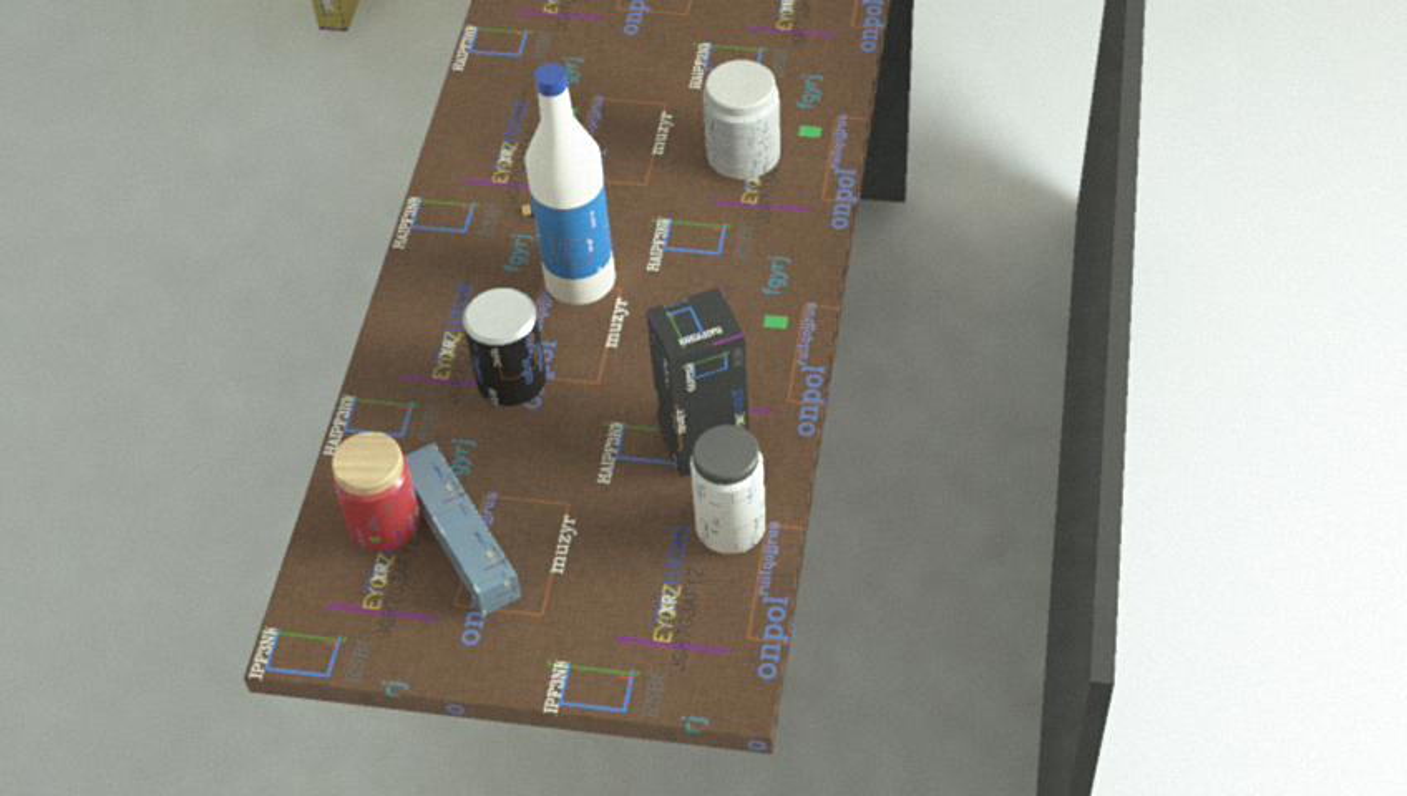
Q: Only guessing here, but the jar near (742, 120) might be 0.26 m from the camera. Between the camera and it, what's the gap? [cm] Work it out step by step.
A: Real size ~ 13.0 cm
Endpoints: (741, 60), (741, 178)
Size in pixels = 178 - 60 = 118 px
Focal length ~ 2080 px
Distance from the camera = focal length * real size / size in pixels = 2080 * 13.0 / 118 = 229.2 cm
